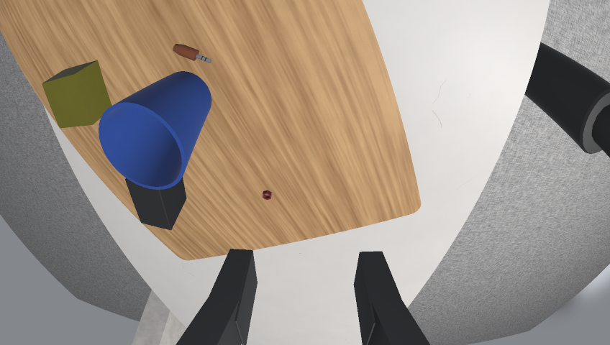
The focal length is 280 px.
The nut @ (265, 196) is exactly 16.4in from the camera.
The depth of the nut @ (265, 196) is 16.4in.
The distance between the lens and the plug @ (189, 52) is 10.7in.
